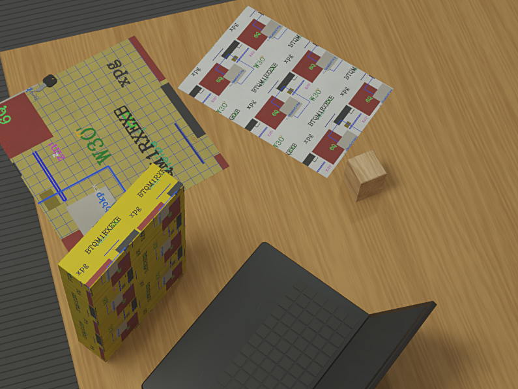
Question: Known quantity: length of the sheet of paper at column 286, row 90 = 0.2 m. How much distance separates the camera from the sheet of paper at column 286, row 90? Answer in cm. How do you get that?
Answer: True size ≈ 20.0 cm (your figure)
Endpoints: (214, 45), (359, 133)
Size in pixels = √((359 - 214)² + (133 - 45)²) = 170 px
Focal length ≈ 1110 px
Distance = focal length · true size / size in pixels = 1110 · 20.0 / 170 = 130.6 cm
